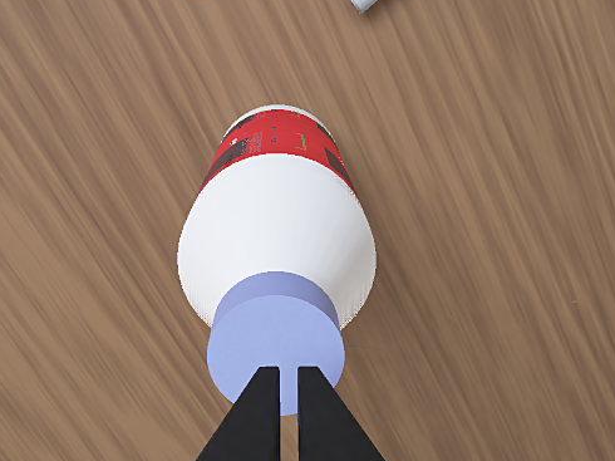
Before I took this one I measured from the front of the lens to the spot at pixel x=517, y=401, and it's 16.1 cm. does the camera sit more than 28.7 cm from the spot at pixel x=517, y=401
nope
